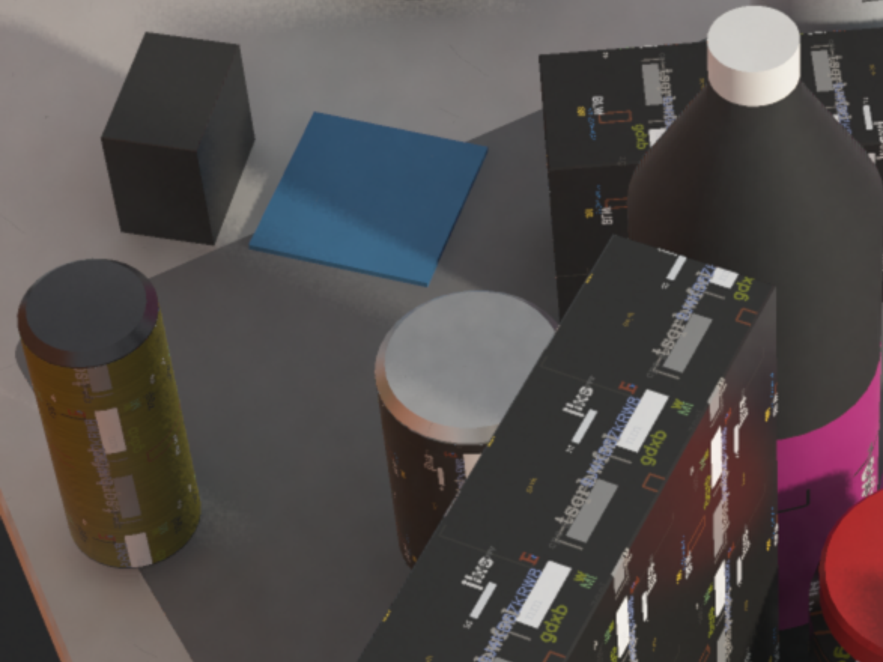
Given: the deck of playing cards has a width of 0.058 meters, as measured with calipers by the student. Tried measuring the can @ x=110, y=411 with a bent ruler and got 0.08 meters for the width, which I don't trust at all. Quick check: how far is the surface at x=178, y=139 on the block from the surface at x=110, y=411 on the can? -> approximately 0.18 meters
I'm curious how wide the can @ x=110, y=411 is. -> approximately 0.05 meters
